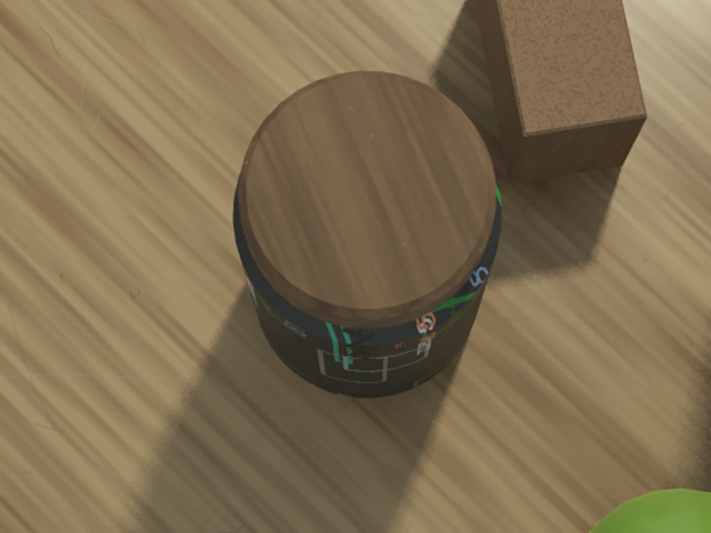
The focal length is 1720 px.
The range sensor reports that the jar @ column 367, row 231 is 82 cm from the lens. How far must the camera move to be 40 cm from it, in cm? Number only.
42

